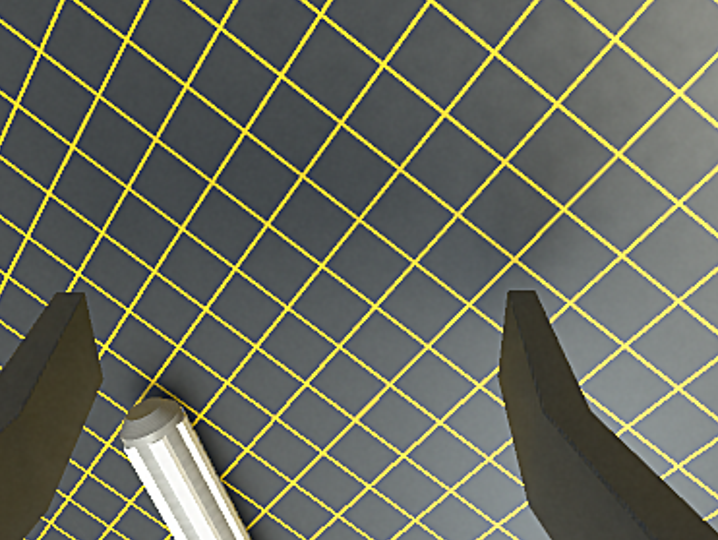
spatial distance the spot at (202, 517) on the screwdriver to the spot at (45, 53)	0.106 m
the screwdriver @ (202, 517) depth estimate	0.185 m
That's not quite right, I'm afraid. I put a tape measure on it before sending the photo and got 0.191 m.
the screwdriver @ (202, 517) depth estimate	0.191 m
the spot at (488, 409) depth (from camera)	0.171 m
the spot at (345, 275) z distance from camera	0.165 m
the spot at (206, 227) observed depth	0.169 m
